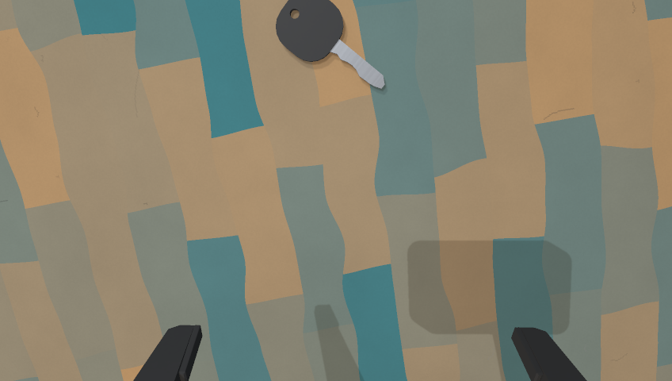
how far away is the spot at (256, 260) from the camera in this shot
roughly 207 millimeters
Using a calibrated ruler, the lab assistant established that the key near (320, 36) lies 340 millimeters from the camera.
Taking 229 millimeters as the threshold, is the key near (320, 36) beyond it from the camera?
yes
